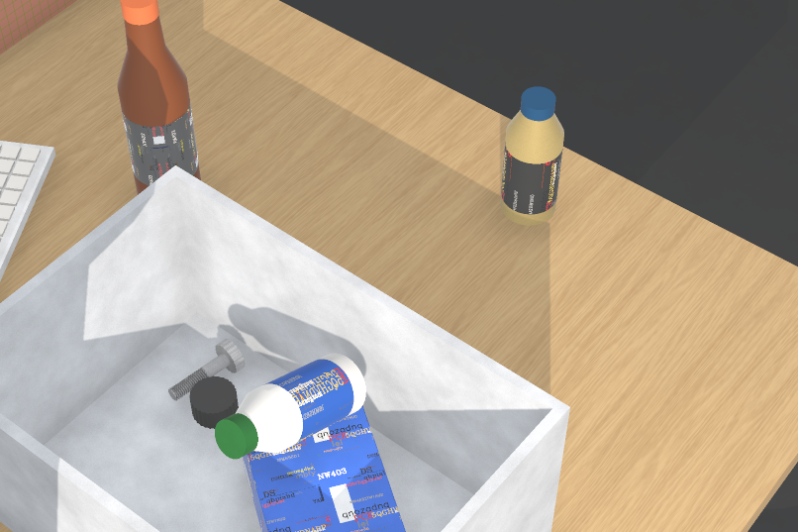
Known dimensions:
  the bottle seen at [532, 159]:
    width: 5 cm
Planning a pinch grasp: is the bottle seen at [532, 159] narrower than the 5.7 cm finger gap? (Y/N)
Y
